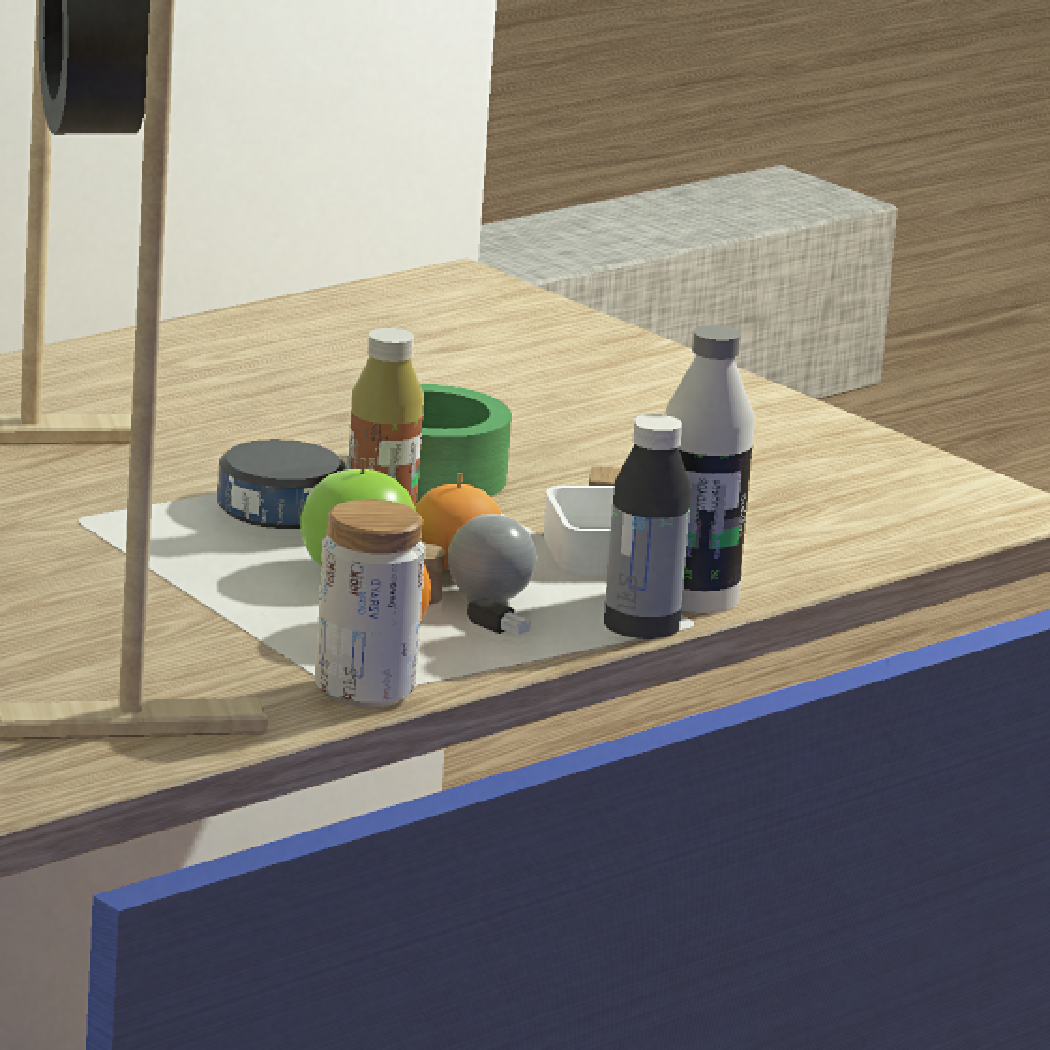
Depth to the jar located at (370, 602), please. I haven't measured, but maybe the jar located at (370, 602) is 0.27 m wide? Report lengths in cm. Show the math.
Real size ≈ 6.1 cm
Opposite edges: (319, 599), (420, 606)
Size in pixels = √((420 - 319)² + (606 - 599)²) = 101 px
Focal length ≈ 4640 px
Depth = focal length · real size / size in pixels = 4640 · 6.1 / 101 = 280.2 cm
